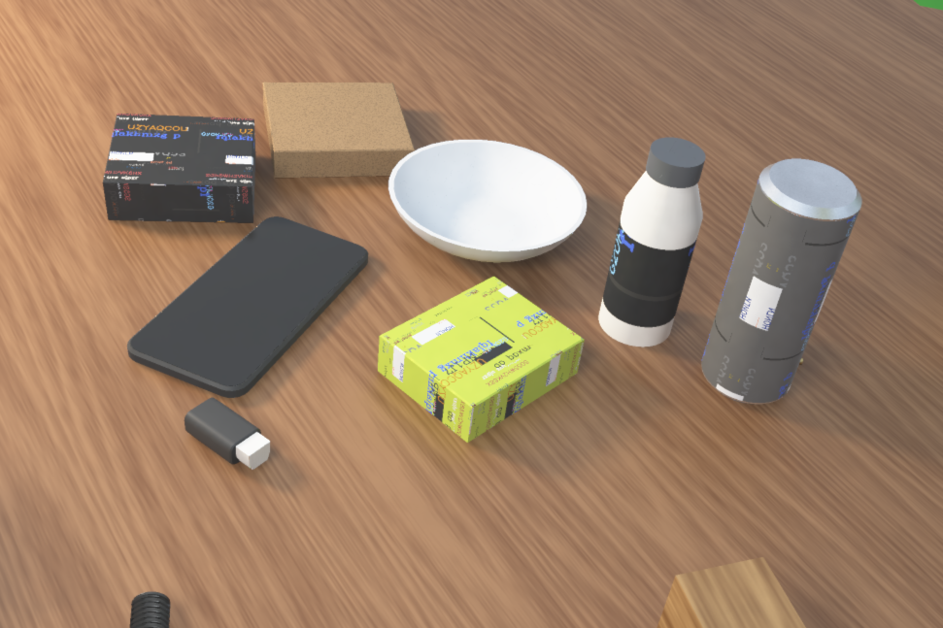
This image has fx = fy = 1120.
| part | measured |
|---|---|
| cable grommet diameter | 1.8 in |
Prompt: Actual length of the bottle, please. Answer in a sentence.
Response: Along its longest axis, the bottle measures 4.9 in.

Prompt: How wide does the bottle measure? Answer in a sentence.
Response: The width across the bottle works out to 1.7 in.

